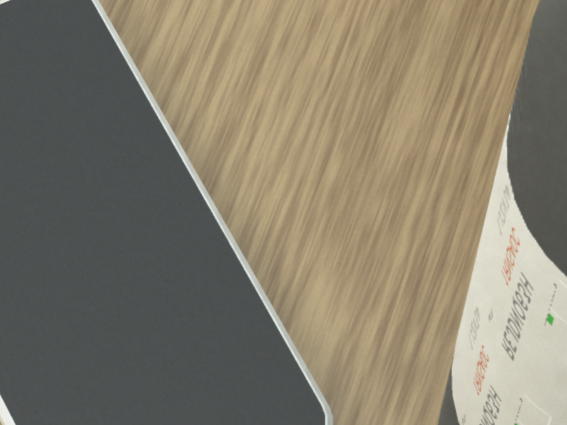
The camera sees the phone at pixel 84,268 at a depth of 26.8 inches.
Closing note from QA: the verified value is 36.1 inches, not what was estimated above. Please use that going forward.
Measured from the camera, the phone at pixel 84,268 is 36.1 inches away.
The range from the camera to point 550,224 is 27.5 inches.
